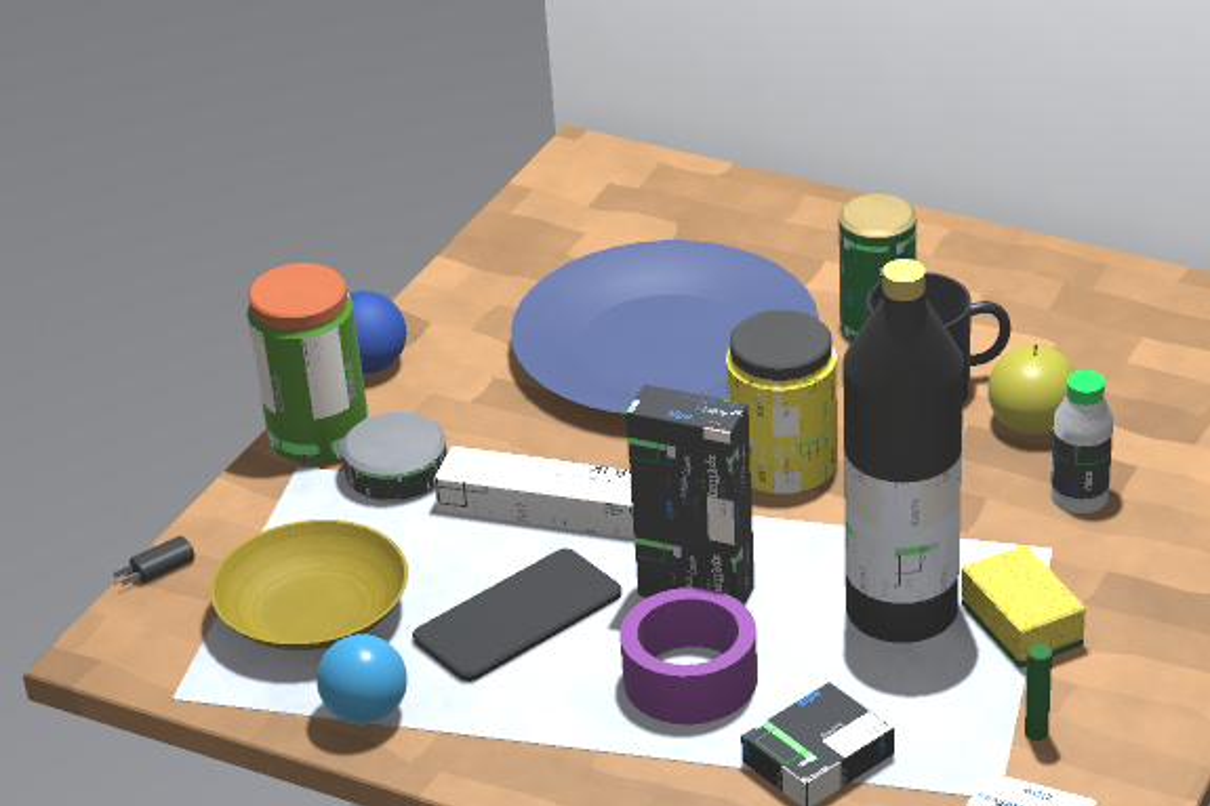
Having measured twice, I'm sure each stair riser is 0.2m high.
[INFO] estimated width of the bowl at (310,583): 0.15m
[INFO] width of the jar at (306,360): 0.08m
